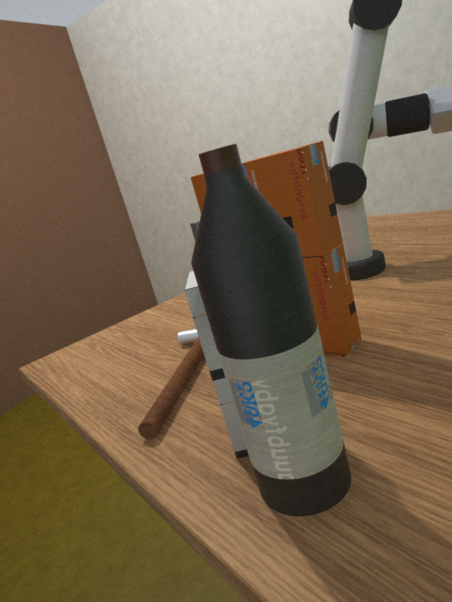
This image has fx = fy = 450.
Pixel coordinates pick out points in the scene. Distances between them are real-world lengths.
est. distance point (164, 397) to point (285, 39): 2837 mm
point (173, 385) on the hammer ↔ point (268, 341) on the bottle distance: 335 mm
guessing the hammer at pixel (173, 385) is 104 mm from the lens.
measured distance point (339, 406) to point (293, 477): 171 mm
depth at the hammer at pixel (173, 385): 643 mm
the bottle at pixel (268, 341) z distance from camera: 340 mm
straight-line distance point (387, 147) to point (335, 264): 2445 mm
